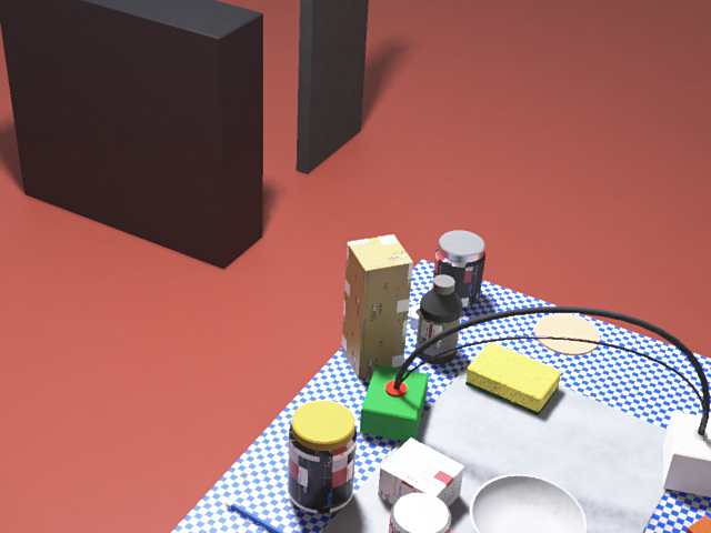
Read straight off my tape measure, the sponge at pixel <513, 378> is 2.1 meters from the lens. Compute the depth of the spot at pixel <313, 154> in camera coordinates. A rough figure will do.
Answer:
approx. 4.7 meters
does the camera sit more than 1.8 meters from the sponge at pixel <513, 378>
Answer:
yes
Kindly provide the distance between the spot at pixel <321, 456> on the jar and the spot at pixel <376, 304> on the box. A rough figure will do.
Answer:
approx. 0.4 meters
